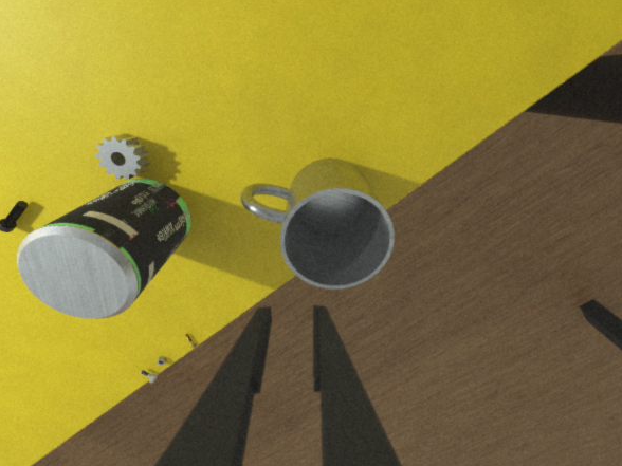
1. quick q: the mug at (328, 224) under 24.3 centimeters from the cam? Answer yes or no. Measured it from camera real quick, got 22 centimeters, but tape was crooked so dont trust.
No
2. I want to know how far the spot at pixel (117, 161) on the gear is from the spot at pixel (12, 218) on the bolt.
12.6 centimeters
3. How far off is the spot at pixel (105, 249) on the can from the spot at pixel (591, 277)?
179.2 centimeters
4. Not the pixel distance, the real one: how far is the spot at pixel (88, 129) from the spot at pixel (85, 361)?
29.8 centimeters
